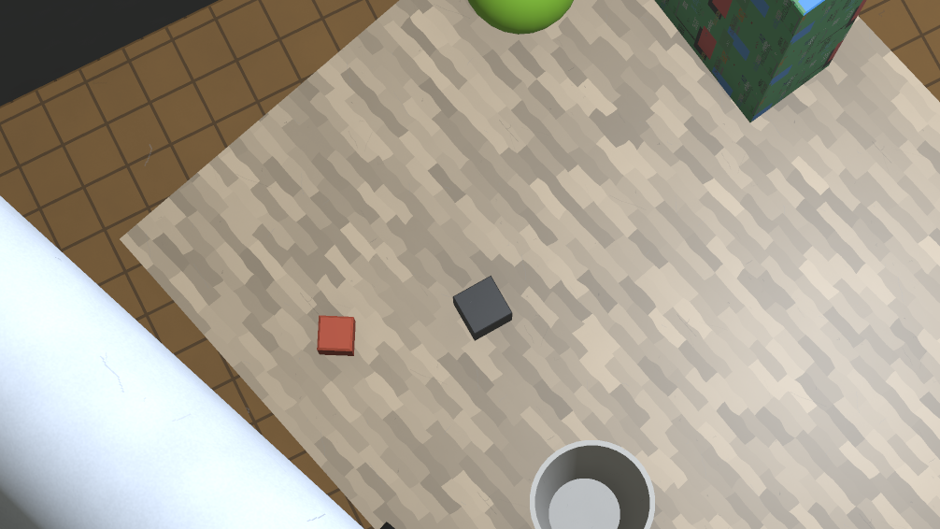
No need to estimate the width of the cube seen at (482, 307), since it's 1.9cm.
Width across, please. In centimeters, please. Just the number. 1.9
